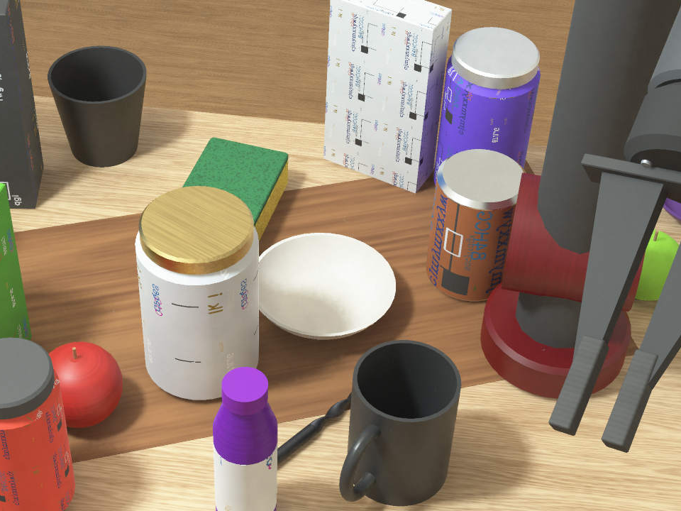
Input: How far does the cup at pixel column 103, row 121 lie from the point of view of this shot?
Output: It's about 1.175 metres away.
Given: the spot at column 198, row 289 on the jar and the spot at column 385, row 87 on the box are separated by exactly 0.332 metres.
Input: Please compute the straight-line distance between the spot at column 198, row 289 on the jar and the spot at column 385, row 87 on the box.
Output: I get 0.332 metres.
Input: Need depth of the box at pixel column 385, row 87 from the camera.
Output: It's 1.242 metres away.
